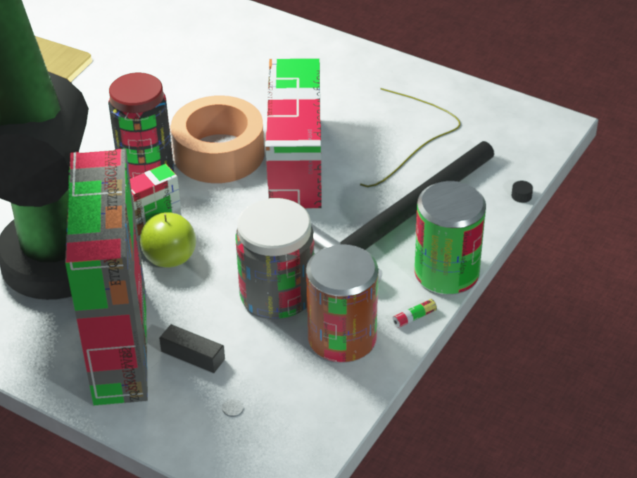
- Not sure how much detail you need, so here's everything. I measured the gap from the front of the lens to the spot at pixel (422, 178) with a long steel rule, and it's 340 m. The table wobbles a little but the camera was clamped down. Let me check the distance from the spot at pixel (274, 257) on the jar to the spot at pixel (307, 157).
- 0.18 m
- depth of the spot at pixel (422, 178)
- 340 m can't be right. It looks like about 1.65 m.
